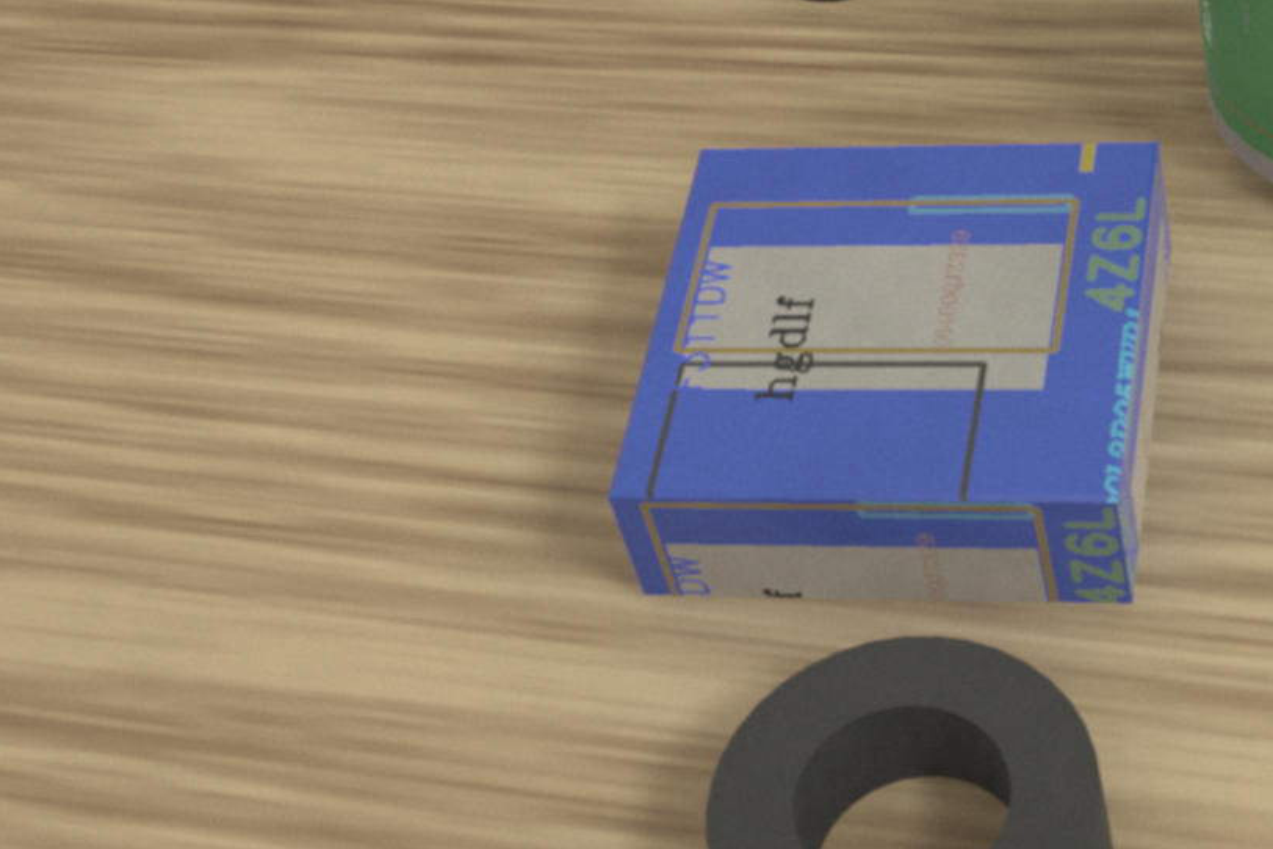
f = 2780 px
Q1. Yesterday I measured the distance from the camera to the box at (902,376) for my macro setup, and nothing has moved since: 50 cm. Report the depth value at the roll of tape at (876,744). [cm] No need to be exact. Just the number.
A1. 47

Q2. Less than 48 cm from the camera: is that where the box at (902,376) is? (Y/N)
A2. N

